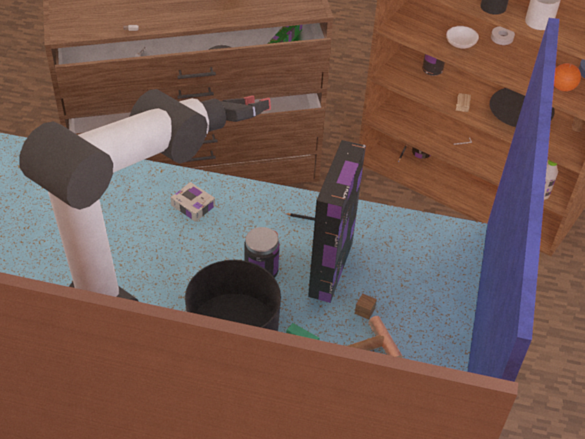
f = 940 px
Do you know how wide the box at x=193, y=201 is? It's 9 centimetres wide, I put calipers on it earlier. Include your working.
Physical size ≈ 9.0 cm (given)
There's nothing to calculate: the width is 9.0 cm.
